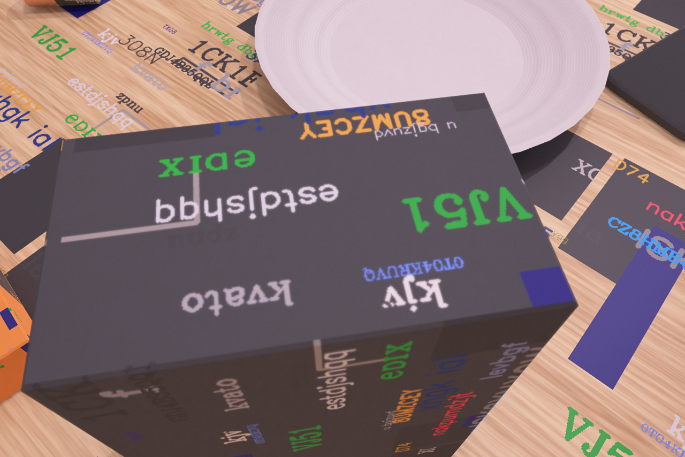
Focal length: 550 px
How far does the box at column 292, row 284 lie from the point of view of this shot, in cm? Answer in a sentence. Measured from the camera, the box at column 292, row 284 is 10.4 centimeters away.
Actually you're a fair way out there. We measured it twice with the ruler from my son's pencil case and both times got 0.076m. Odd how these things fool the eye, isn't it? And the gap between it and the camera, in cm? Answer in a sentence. The box at column 292, row 284 sits 7.6 centimeters from the camera.
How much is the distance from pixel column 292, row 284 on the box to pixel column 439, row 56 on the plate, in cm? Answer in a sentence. The vector from pixel column 292, row 284 on the box to pixel column 439, row 56 on the plate has a length of 22.8 centimeters.
